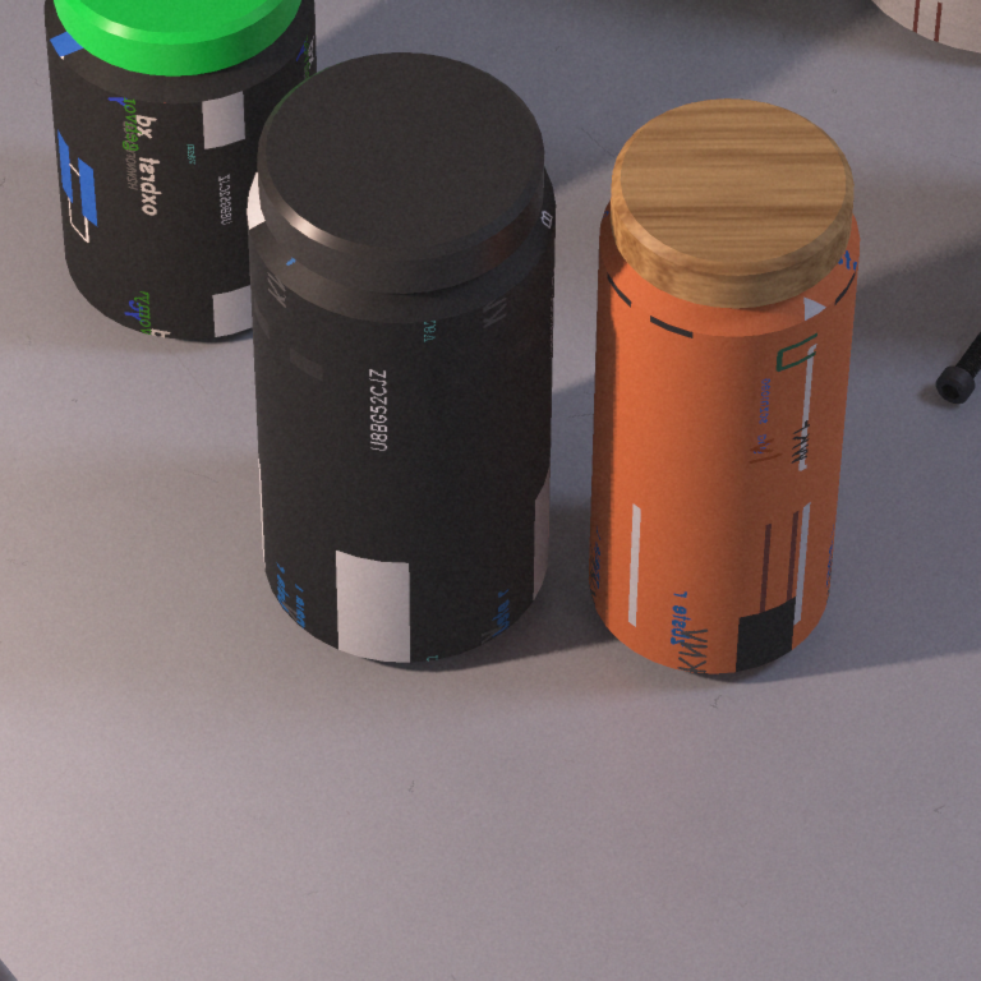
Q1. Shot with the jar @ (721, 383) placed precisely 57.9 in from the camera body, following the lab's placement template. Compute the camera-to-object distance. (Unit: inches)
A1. 57.9

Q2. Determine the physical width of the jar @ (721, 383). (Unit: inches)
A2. 2.9

